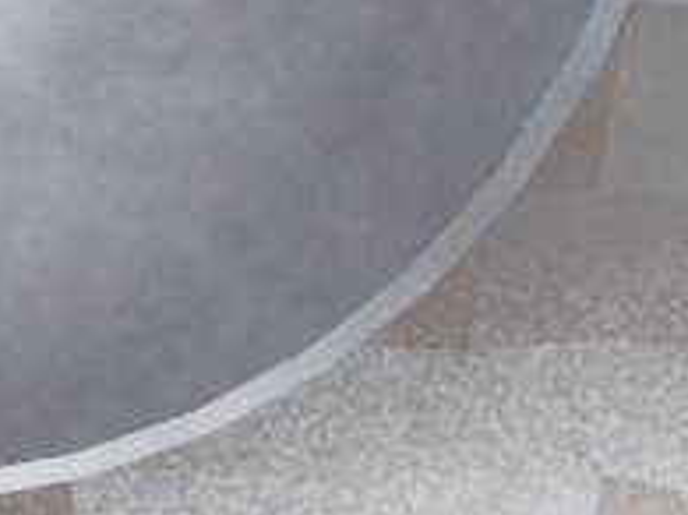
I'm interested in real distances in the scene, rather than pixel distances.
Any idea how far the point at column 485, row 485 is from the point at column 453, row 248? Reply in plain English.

Somewhere around 98 millimetres.

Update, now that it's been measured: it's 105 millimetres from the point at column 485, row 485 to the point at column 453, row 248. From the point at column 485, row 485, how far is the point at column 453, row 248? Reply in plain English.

According to the information above, 105 millimetres.

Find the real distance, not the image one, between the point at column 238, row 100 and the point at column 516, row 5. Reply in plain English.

45 millimetres

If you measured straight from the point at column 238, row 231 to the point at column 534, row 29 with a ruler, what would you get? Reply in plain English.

I get 47 millimetres.

